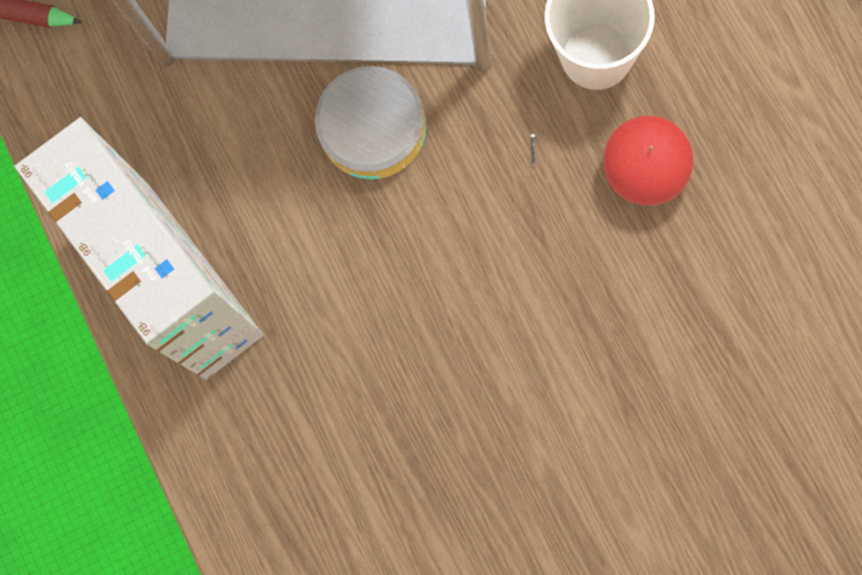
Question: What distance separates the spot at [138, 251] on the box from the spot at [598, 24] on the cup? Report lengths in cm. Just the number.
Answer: 43.4

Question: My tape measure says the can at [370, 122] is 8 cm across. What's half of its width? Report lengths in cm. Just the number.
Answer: 4

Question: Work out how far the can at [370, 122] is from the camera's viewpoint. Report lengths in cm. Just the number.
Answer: 128.5

